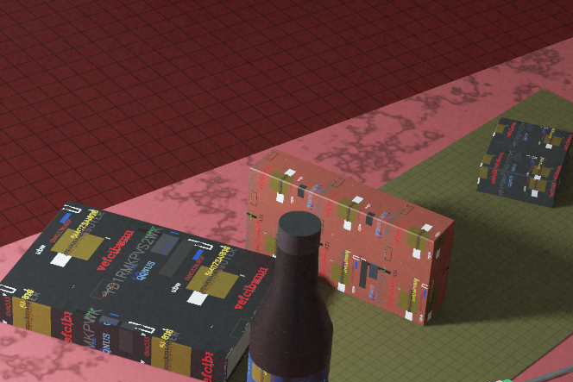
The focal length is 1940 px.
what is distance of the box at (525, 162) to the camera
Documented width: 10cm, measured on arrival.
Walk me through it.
Actual span = 10.0 cm (from the question)
Endpoints: (486, 153), (565, 171)
Apparent span = √((565 − 486)² + (171 − 153)²) = 81 px
Distance from the camera = focal length × actual span / apparent span = 1940 × 10.0 / 81 = 239.5 cm
